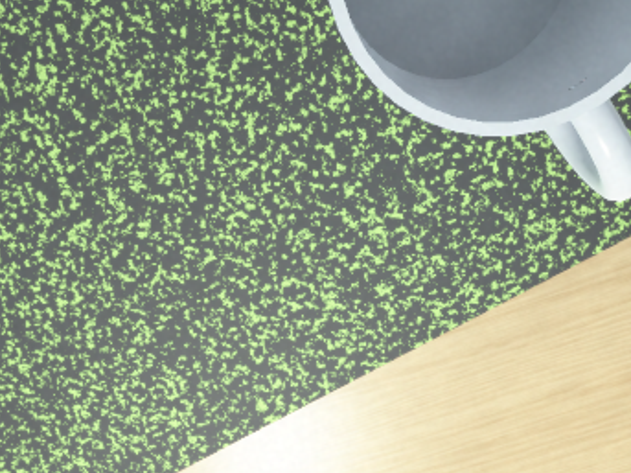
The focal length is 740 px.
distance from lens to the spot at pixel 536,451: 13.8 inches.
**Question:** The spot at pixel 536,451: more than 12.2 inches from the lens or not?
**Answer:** yes

